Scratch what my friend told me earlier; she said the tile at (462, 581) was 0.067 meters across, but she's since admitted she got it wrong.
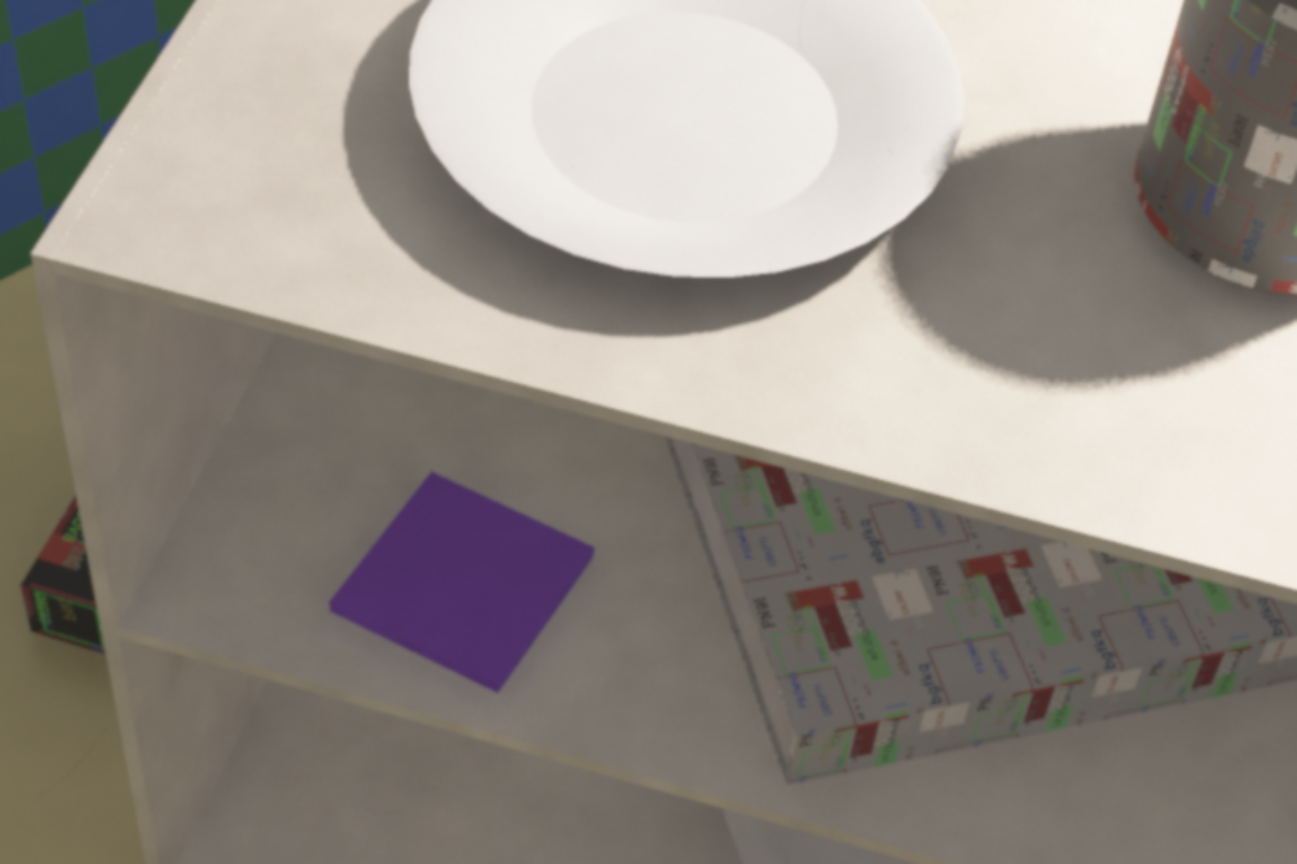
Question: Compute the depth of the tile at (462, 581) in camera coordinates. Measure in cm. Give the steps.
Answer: Real size ≈ 6.5 cm
Edge pixels: (379, 537), (546, 621)
Size in the image = √((546 - 379)² + (621 - 537)²) = 187 px
Focal length ≈ 2440 px
Distance from the camera = focal length · real size / size in the image = 2440 · 6.5 / 187 = 84.8 cm
